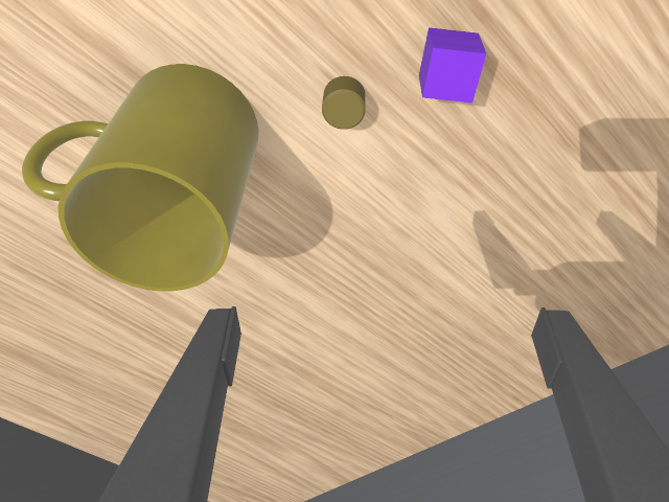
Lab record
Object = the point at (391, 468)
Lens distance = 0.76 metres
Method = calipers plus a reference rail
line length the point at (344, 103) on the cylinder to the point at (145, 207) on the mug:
0.15 metres
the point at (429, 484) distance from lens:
0.697 metres
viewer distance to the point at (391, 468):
0.76 metres
